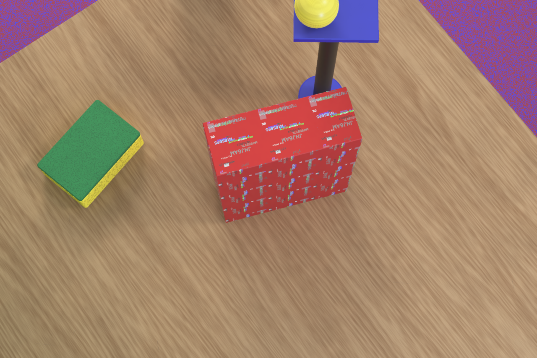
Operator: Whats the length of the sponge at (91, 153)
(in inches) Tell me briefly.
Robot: 4.4 inches, roughly.
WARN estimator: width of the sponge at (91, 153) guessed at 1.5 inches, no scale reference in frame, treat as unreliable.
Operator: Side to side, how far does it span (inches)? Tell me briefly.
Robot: 3.1 inches
